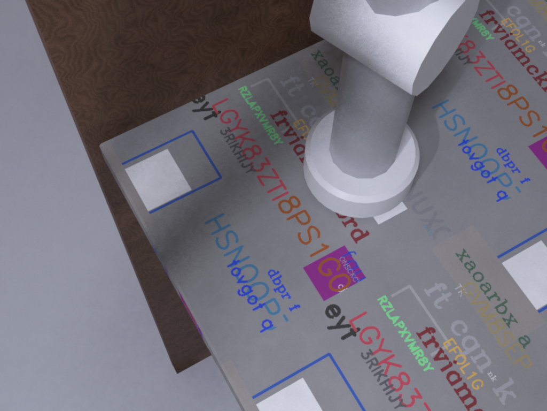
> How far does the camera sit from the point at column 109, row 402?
133.5 cm
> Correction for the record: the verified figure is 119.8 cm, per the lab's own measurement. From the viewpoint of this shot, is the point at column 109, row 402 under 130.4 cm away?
yes
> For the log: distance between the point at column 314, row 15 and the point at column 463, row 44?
25.7 cm
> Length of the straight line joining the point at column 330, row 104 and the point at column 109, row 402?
75.3 cm
